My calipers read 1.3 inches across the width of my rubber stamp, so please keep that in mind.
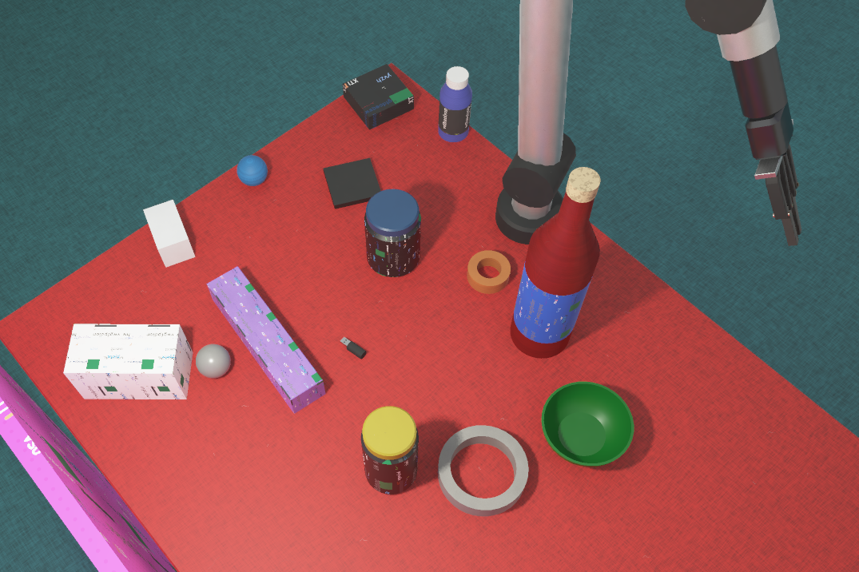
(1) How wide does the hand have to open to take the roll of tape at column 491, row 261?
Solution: 2.2 inches.
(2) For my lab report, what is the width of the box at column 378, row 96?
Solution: 3.3 inches.
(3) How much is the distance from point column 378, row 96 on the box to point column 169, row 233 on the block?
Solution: 14.7 inches.
